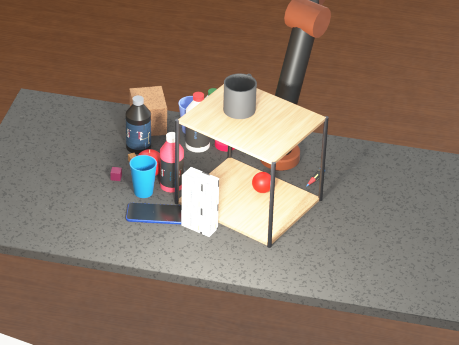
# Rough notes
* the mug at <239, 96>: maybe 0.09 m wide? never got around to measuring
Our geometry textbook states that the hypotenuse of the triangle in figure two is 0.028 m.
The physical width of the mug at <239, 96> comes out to 0.08 m.
